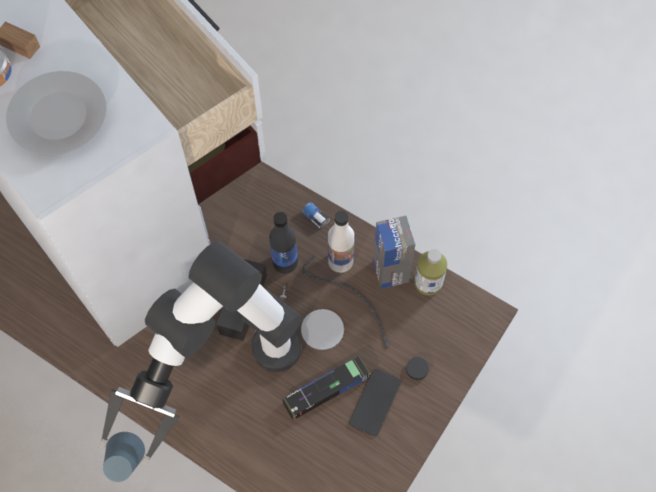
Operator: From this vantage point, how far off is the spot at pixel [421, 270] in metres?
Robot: Looks like 2.15 meters.
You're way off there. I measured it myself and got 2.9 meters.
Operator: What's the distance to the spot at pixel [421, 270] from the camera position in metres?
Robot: Depth: 2.9 meters.
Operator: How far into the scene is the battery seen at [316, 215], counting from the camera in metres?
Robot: 3.1 meters.
